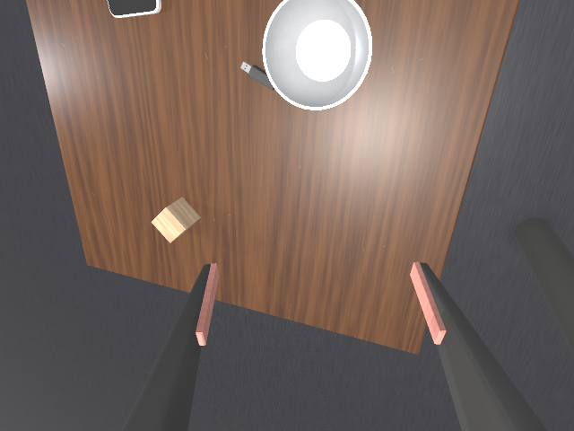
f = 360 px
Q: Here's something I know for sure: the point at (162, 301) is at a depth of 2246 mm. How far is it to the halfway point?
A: 1123 mm.
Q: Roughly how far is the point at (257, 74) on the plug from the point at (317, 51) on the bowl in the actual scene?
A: 98 mm.
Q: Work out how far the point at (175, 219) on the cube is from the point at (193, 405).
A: 2383 mm.
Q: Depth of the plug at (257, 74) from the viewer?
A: 569 mm.
